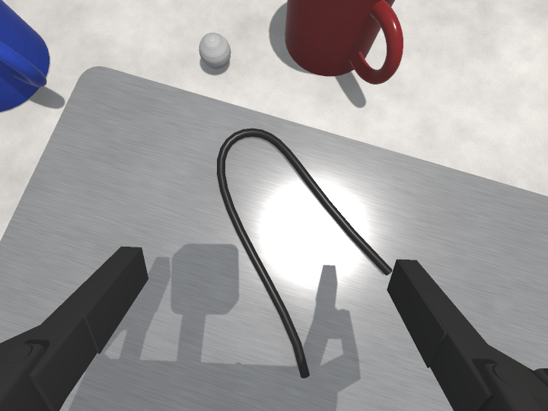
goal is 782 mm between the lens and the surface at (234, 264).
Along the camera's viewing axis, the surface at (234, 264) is 194 mm out.
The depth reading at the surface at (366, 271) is 195 mm.
